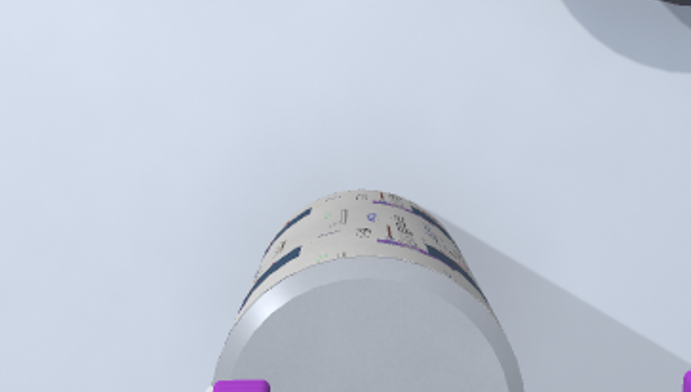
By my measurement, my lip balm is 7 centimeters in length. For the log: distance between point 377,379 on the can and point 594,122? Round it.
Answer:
Roughly 14 centimeters in a straight line.
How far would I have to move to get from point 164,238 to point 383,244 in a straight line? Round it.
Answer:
The distance is about 12 centimeters.
